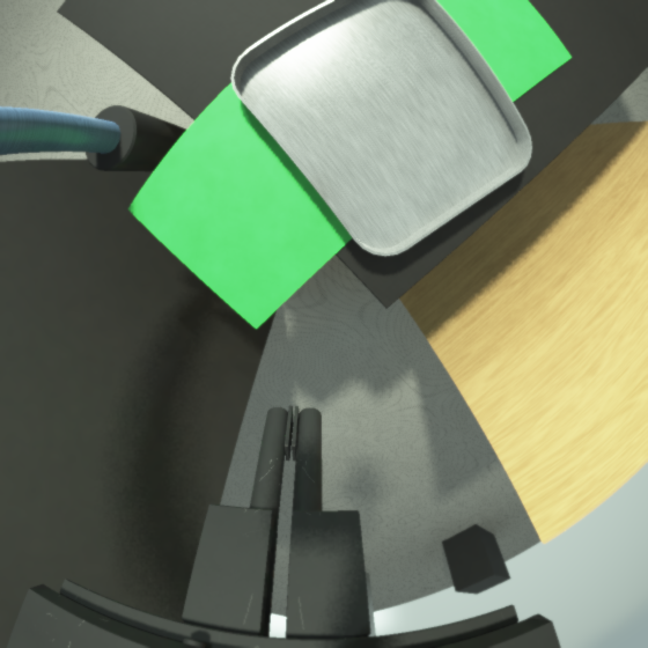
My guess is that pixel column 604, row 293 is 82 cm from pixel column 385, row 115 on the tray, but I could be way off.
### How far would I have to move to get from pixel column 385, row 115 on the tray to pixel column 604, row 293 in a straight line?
55 cm

